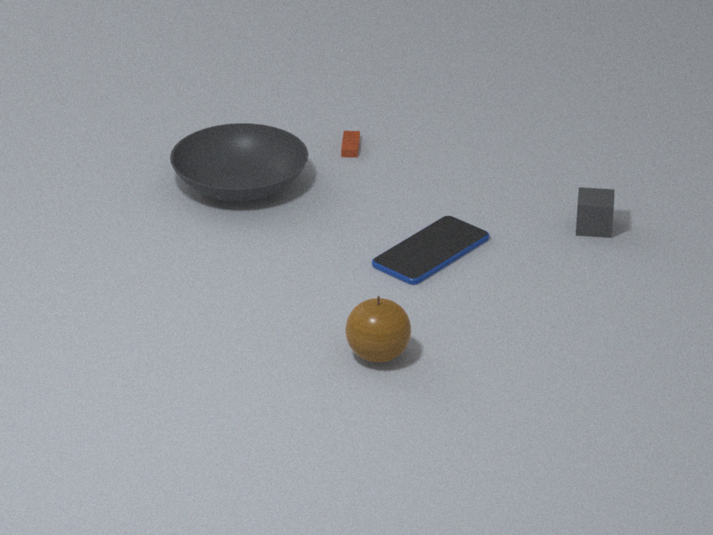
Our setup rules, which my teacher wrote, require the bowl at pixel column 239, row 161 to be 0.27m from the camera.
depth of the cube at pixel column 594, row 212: 2.52m
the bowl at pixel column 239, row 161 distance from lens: 2.68m
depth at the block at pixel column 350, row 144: 2.71m
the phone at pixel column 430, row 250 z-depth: 2.5m
